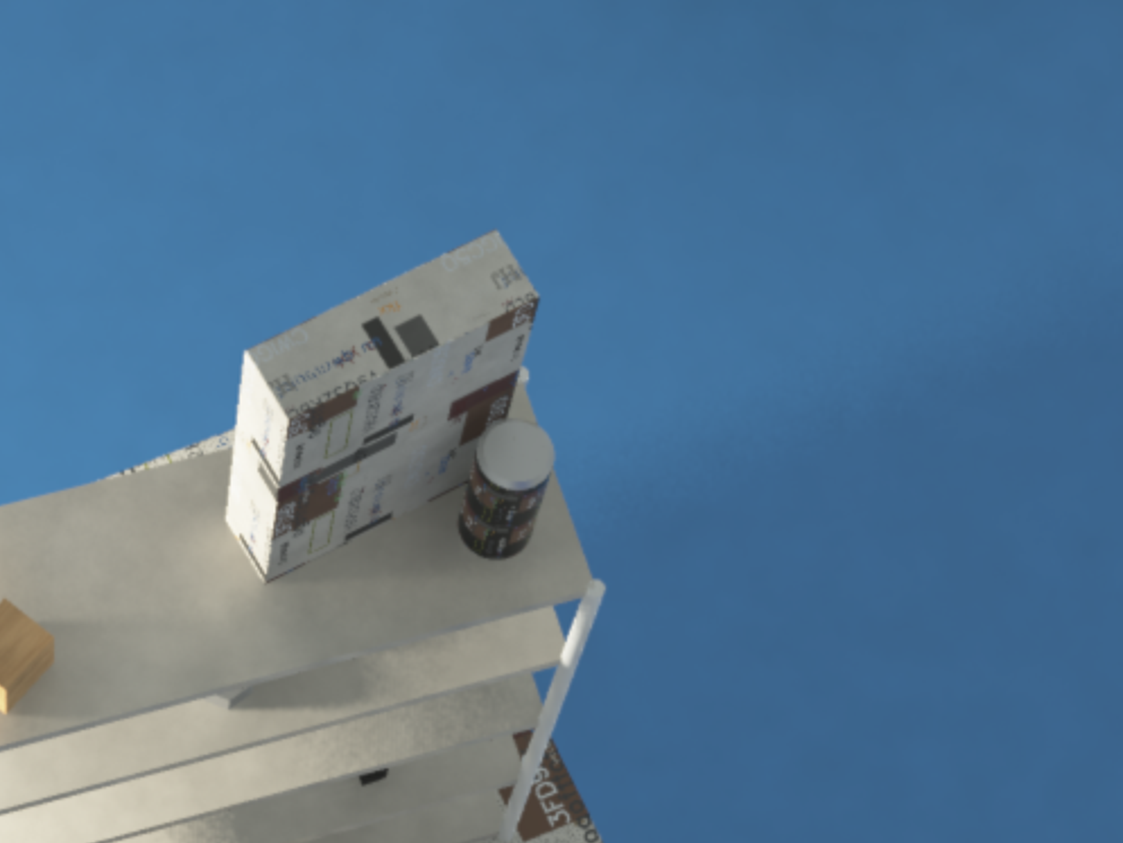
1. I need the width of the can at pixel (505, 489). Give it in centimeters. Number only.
5
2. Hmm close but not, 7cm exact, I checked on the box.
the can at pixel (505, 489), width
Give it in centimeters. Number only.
7
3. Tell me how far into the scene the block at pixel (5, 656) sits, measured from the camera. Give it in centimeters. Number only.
337
